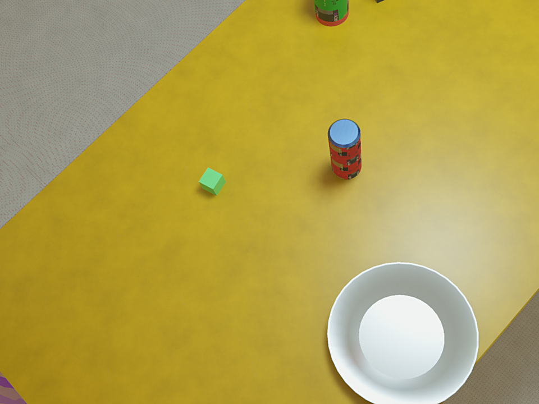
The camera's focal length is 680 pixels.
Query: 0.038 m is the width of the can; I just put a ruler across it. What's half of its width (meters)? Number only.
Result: 0.019
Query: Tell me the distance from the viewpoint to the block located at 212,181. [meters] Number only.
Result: 0.913
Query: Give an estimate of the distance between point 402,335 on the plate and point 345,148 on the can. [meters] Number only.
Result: 0.235
